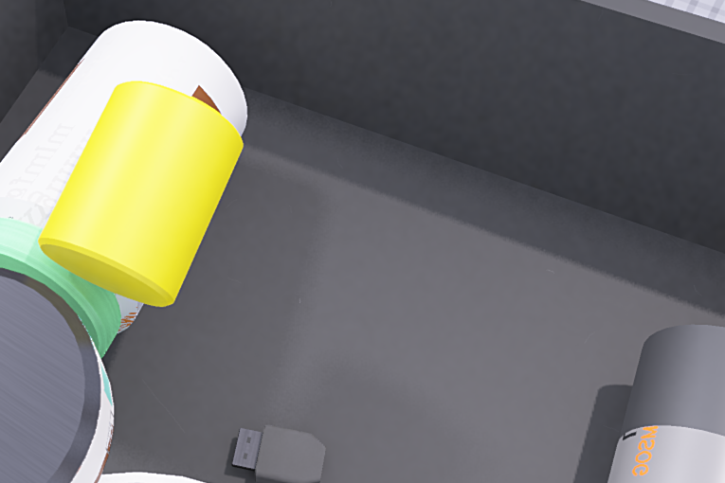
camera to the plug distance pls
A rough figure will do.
Approx. 41 cm
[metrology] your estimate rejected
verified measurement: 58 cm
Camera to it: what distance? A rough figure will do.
58 cm
